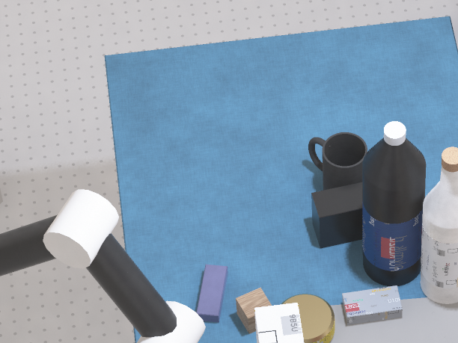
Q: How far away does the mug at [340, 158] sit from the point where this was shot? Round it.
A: Measured from the camera, the mug at [340, 158] is 3.3m away.
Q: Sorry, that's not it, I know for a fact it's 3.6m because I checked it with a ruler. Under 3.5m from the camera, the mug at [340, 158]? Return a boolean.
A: False
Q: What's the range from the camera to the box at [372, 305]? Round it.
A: The scene depth at the box at [372, 305] is 3.5m.
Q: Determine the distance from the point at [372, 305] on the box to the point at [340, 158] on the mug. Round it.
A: A straight line from the point at [372, 305] on the box to the point at [340, 158] on the mug would be 0.3m long.
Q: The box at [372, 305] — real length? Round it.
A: The span of the box at [372, 305] along its longest direction is 0.1m.
